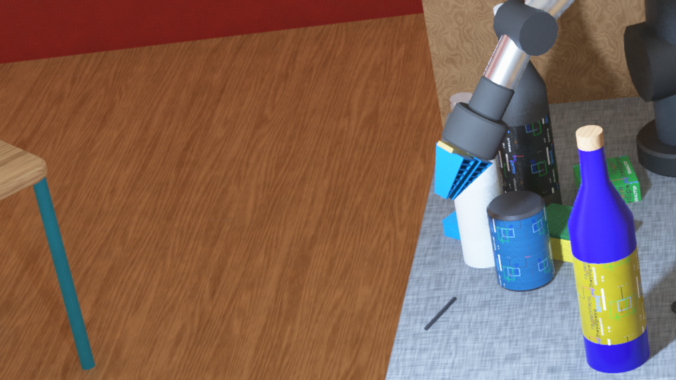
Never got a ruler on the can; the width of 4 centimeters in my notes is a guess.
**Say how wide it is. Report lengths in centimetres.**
about 7 centimeters

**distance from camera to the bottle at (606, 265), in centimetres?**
about 259 centimeters

